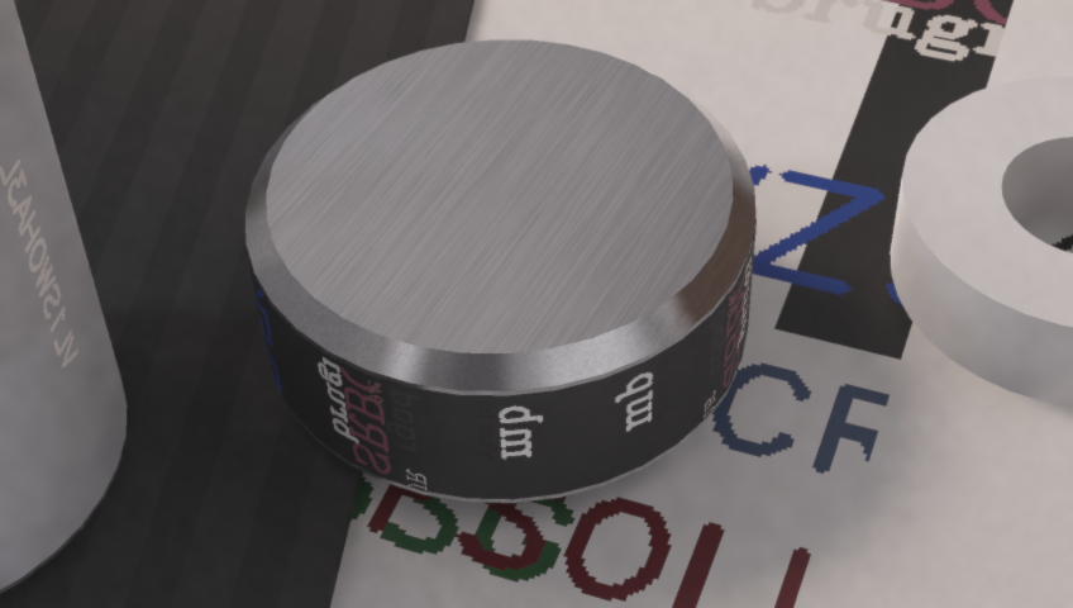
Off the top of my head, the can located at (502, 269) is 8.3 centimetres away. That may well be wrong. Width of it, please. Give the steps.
Depth ≈ 29.3 cm
Edges: (251, 271), (752, 271)
Size in pixels = 752 − 251 = 501 px
Focal length ≈ 1820 px
Actual size = depth × size in pixels / focal length = 29.3 × 501 / 1820 = 8.1 cm
